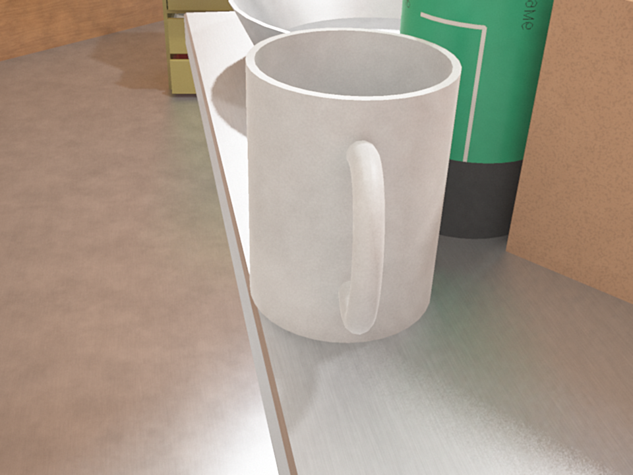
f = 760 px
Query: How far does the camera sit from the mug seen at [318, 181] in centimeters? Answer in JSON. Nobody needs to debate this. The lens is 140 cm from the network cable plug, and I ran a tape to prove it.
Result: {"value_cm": 25.9}
